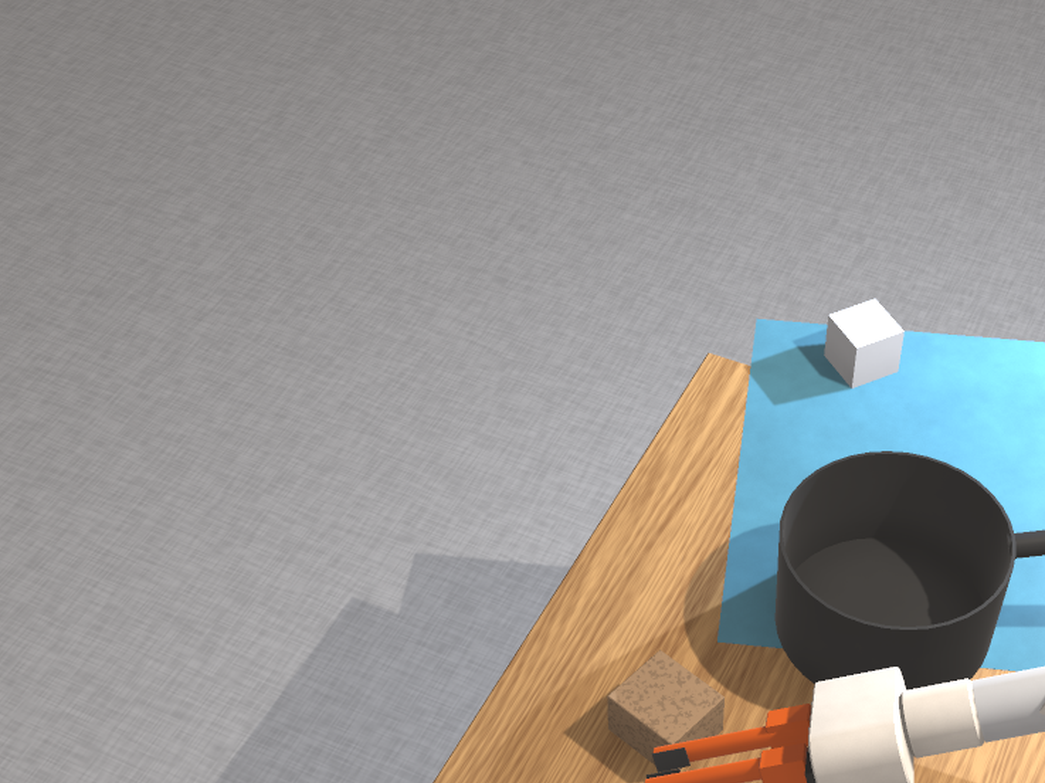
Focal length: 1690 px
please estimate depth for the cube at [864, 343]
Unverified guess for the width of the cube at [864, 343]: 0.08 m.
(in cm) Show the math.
Physical size ~ 8.4 cm
Edges: (825, 357), (902, 329)
Size in pixels = sqrt((902 - 825)**2 + (357 - 329)**2) = 82 px
Distance = focal length * physical size / size in pixels = 1690 * 8.4 / 82 = 173.1 cm
